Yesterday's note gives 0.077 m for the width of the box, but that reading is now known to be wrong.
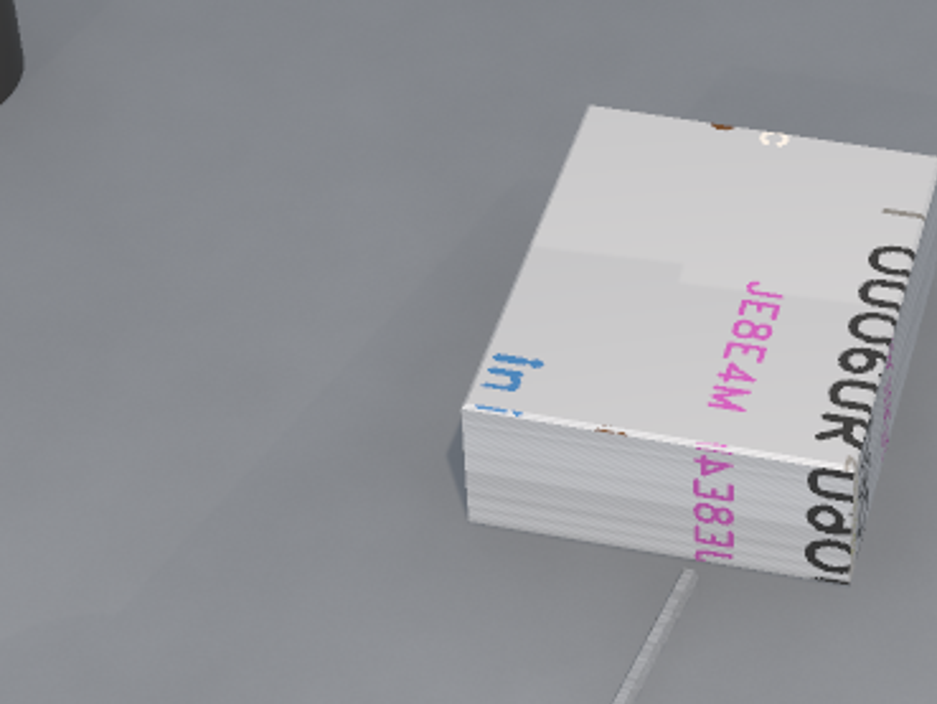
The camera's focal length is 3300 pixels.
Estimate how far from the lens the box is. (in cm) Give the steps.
True size: about 7.5 cm
Opposite edges: (505, 306), (906, 373)
Apparent size = sqrt((906 - 505)^2 + (373 - 306)^2) = 407 px
Depth = focal length * true size / apparent size = 3300 * 7.5 / 407 = 60.8 cm
